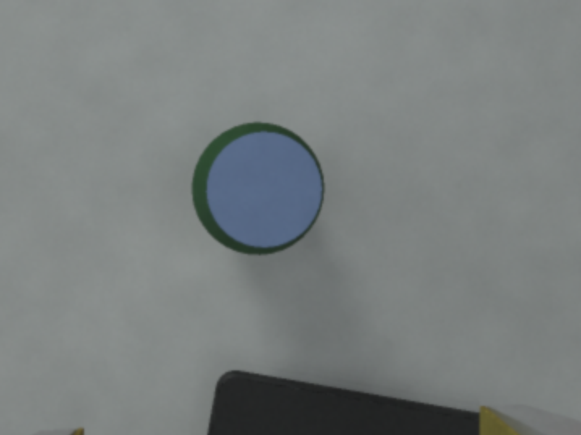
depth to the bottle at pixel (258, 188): 15.2 centimeters.
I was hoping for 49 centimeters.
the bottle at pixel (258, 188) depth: 15.2 centimeters.
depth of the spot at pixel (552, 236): 30.1 centimeters.
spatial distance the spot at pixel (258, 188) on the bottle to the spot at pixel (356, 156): 14.5 centimeters.
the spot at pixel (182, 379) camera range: 28.7 centimeters.
